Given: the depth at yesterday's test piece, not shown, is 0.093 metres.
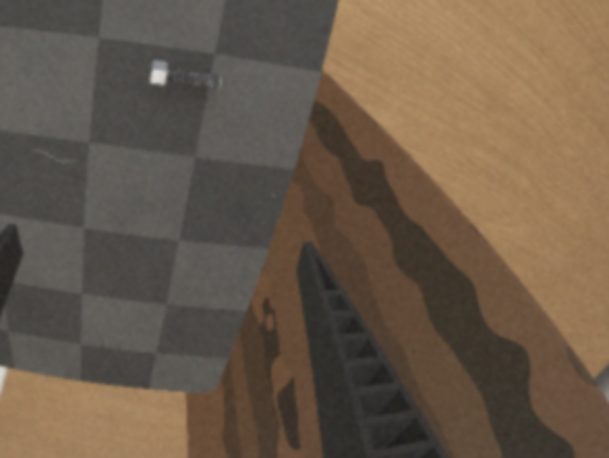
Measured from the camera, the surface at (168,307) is 0.253 metres away.
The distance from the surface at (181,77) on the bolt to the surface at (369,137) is 0.494 metres.
